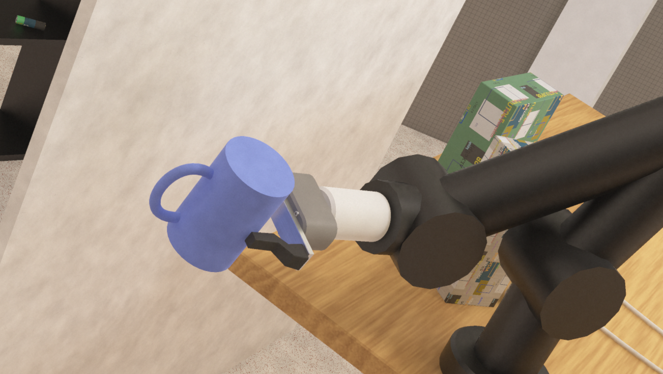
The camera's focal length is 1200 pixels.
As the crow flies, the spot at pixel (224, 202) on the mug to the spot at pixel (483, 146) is 60.3cm.
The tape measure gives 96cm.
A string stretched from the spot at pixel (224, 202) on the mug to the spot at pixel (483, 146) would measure 96cm.
